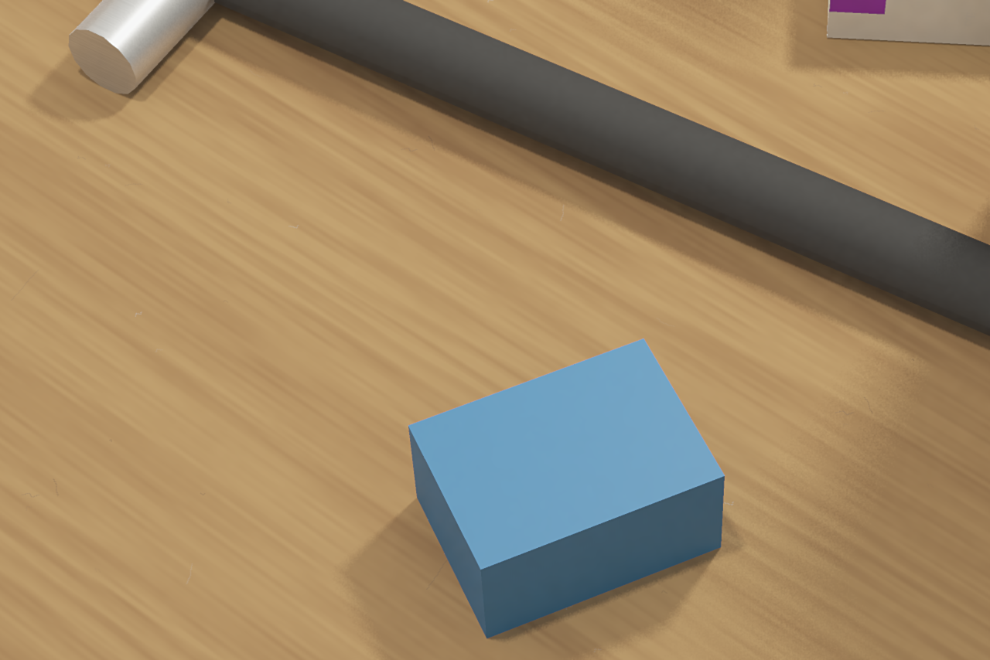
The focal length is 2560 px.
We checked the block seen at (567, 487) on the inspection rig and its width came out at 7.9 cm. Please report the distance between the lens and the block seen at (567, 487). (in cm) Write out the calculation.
Physical span ≈ 7.9 cm (given)
Edge pixels: (436, 536), (699, 433)
Span in pixels = √((699 - 436)² + (536 - 433)²) = 282 px
Depth = focal length · physical span / span in pixels = 2560 · 7.9 / 282 = 71.7 cm
